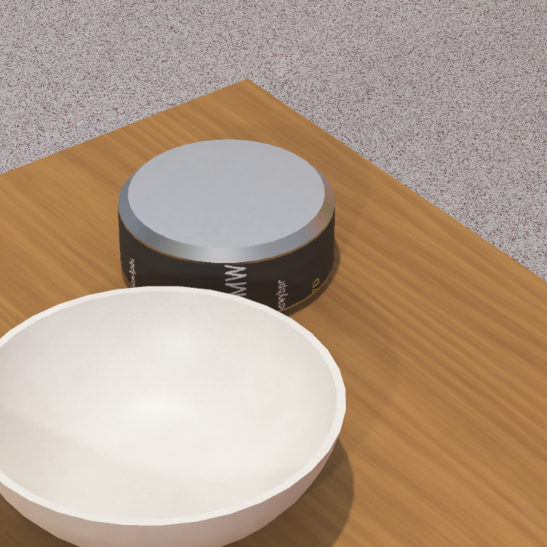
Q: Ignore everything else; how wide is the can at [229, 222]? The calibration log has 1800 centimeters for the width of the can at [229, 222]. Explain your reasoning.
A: 1800 centimeters can't be right, so I'll go by the picture.
Depth ≈ 92.0 cm
Edge pixels: (118, 201), (333, 238)
Apparent span = √((333 - 118)² + (238 - 201)²) = 218 px
Focal length ≈ 2370 px
Physical span = depth · apparent span / focal length = 92.0 · 218 / 2370 = 8.5 cm
